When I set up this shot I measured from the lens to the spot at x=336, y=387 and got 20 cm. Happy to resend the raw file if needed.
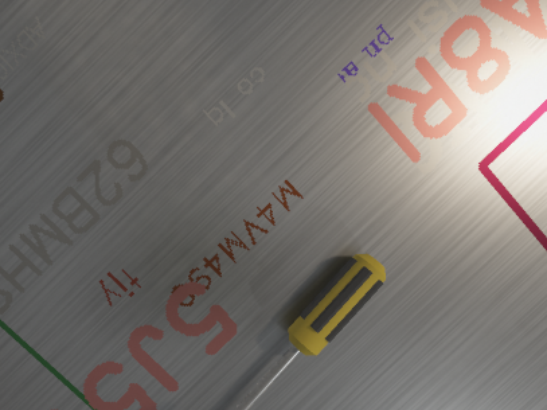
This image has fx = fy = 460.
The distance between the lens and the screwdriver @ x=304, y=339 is 18 cm.
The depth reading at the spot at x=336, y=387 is 20 cm.
